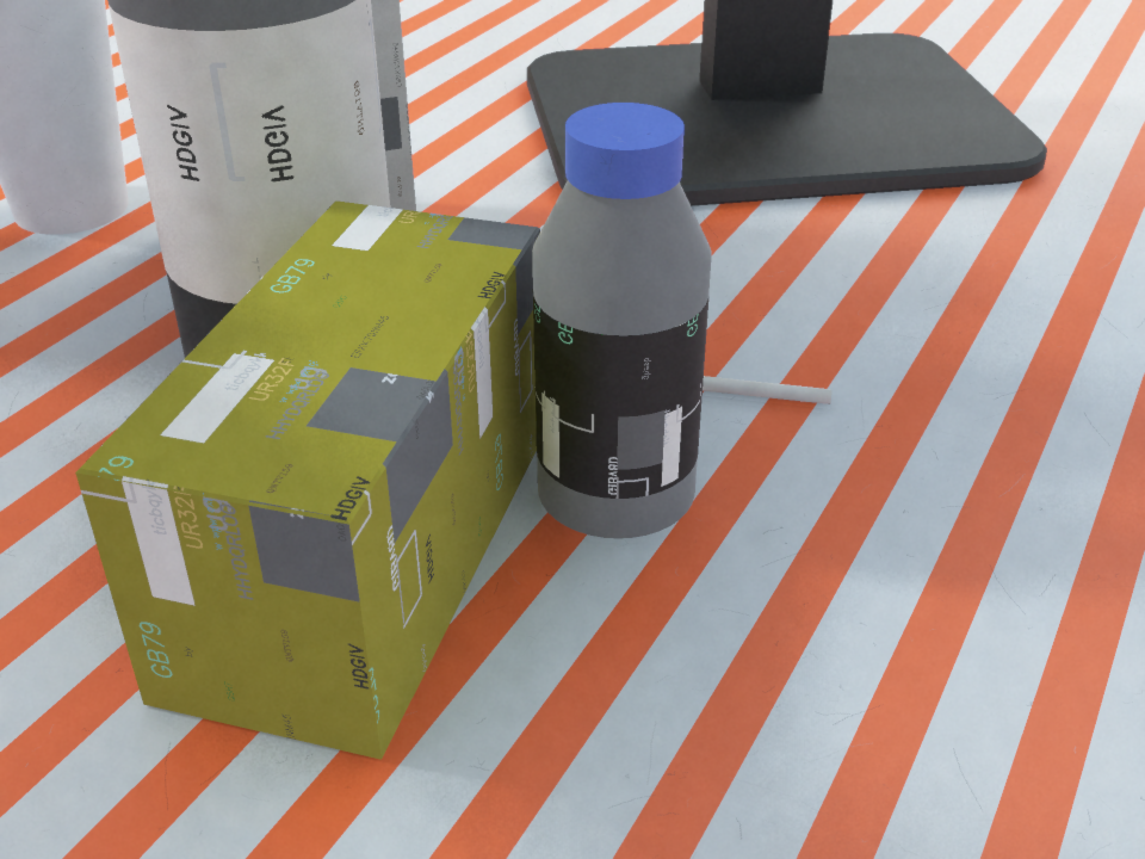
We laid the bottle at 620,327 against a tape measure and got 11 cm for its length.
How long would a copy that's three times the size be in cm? 33
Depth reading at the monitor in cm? 55
